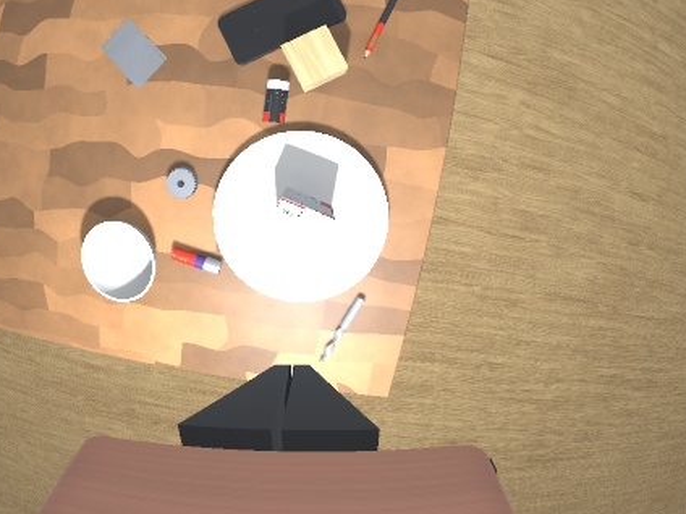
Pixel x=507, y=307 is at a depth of 64 inches.
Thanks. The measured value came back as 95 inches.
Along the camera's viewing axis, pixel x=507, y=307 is 95 inches out.
